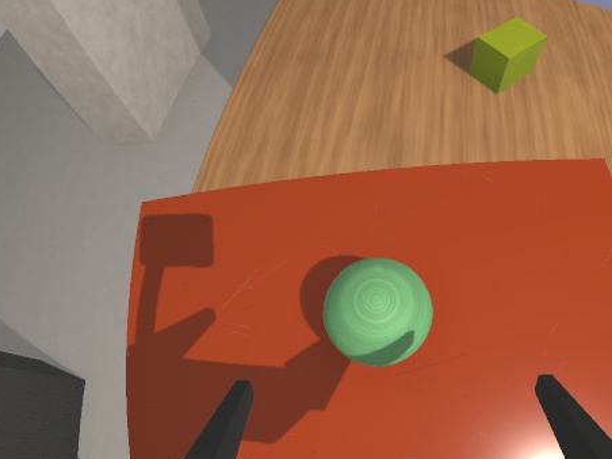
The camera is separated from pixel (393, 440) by 0.22 meters.
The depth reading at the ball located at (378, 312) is 0.19 meters.
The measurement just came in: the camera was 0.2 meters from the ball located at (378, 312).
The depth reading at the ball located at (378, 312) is 0.2 meters.
